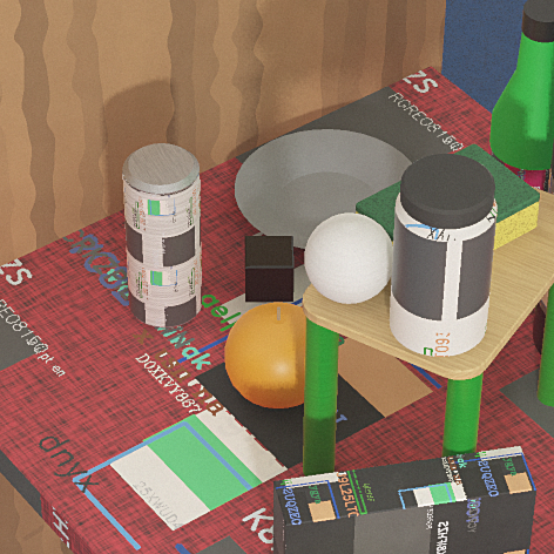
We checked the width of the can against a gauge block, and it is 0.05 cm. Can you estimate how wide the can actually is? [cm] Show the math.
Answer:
0.05 cm can't be right, so I'll go by the picture.
Depth ≈ 176.0 cm
Endpoints: (126, 236), (200, 233)
Span in pixels = √((200 - 126)² + (236 - 233)²) = 74 px
Focal length ≈ 2520 px
Actual span = depth × span in pixels / focal length = 176.0 × 74 / 2520 = 5.2 cm
